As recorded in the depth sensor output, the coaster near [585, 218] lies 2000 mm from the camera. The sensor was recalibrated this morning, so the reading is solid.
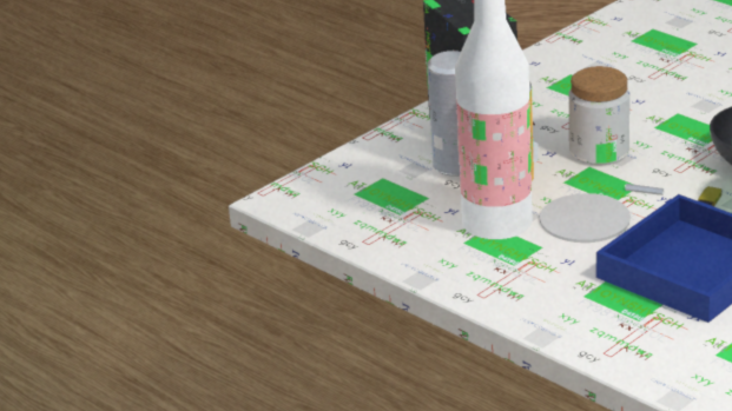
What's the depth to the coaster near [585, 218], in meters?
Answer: 2m.
